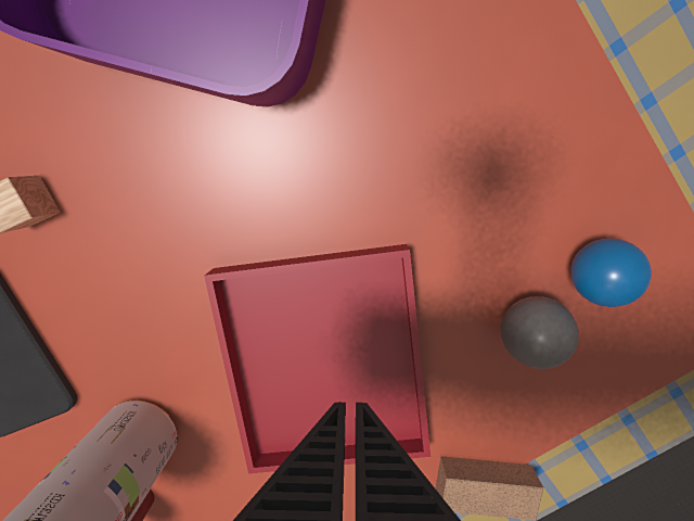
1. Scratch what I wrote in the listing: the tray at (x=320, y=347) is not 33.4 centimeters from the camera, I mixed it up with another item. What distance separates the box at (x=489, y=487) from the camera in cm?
around 28 centimeters
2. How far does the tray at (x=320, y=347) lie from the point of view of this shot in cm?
around 28.1 centimeters
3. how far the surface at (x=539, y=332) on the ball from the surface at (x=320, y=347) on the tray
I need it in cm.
around 13.4 centimeters
